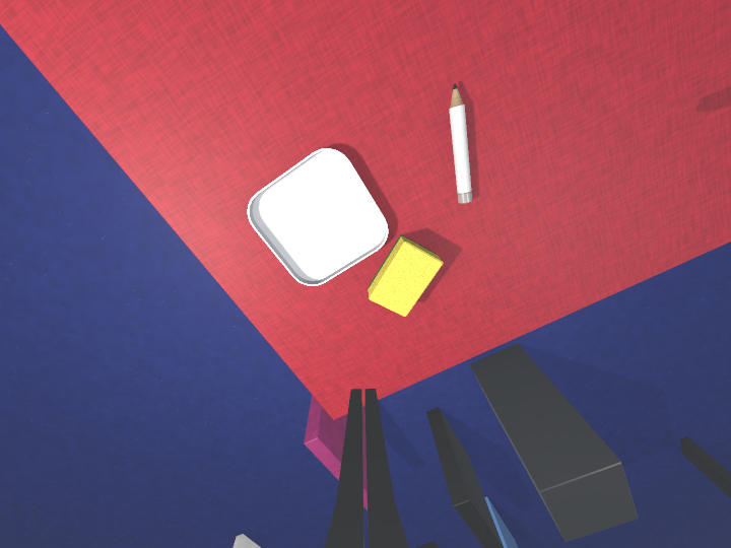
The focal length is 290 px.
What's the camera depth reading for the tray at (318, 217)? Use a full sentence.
The camera sees the tray at (318, 217) at a depth of 38.3 cm.
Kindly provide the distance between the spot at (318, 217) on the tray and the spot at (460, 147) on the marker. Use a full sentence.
A string stretched from the spot at (318, 217) on the tray to the spot at (460, 147) on the marker would measure 19.6 cm.
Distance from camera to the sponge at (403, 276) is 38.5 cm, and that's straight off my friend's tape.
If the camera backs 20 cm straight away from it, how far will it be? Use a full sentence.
Going by the figure you gave, it's 58.5 cm.
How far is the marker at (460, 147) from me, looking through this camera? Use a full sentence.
The depth of the marker at (460, 147) is 34.5 cm.
